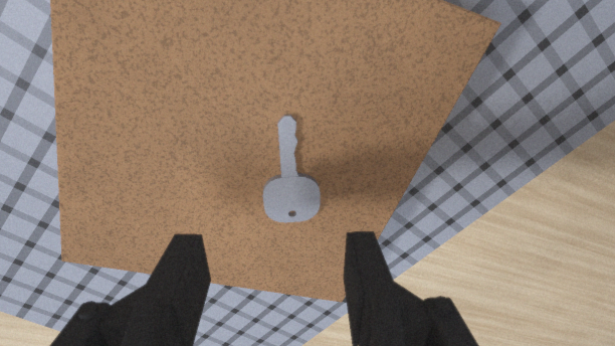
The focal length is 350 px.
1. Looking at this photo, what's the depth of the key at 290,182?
~161 mm
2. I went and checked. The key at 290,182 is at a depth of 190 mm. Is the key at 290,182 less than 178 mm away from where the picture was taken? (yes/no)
No
